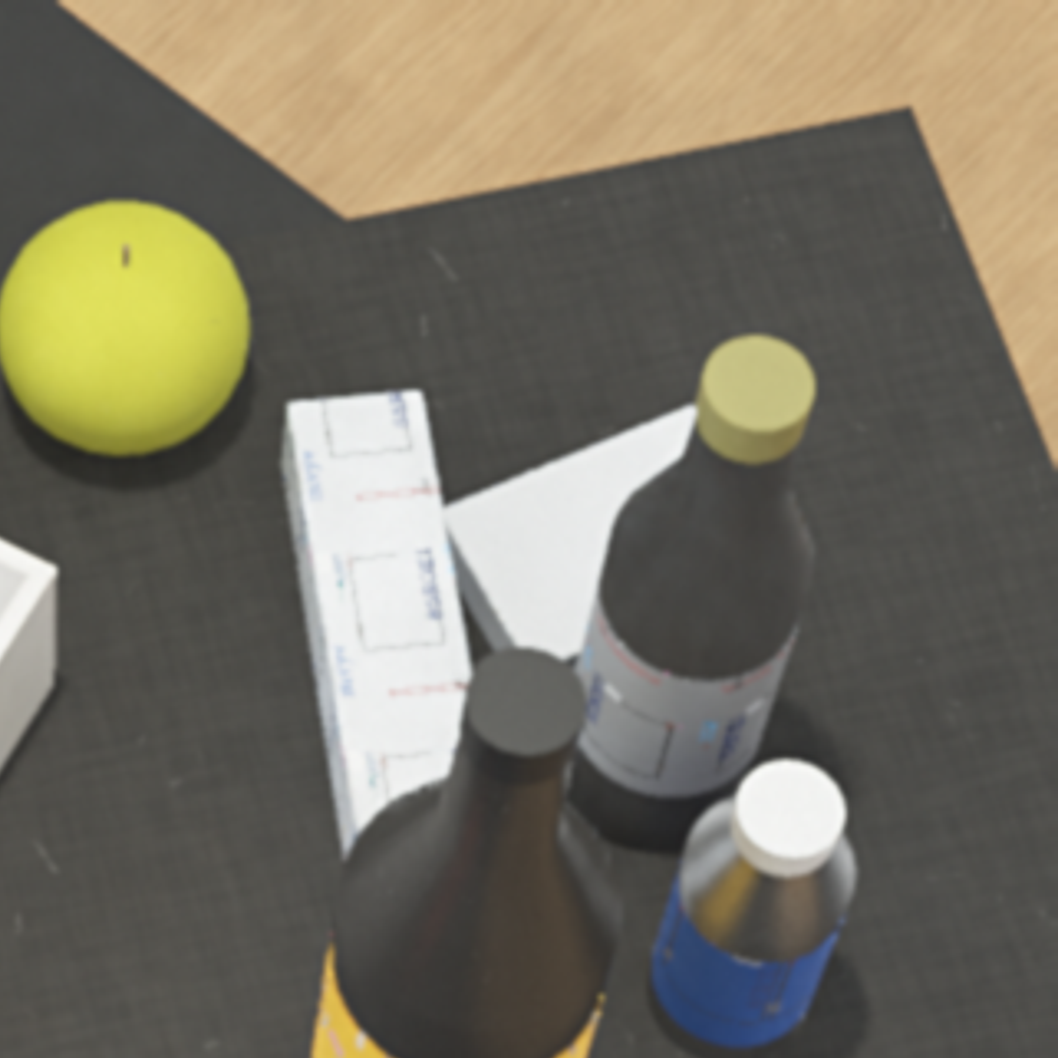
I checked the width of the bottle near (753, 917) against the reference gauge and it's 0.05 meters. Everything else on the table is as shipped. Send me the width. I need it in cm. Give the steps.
Physical size = 5.0 cm (given)
Answer: 5.0 cm
